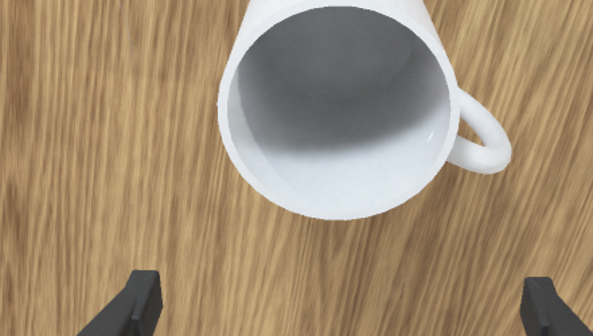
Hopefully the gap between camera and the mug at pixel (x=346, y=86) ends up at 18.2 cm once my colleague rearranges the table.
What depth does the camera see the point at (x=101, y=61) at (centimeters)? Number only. 34.8
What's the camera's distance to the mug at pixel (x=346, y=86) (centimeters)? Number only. 34.4
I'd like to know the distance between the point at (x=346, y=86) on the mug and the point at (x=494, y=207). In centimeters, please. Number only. 10
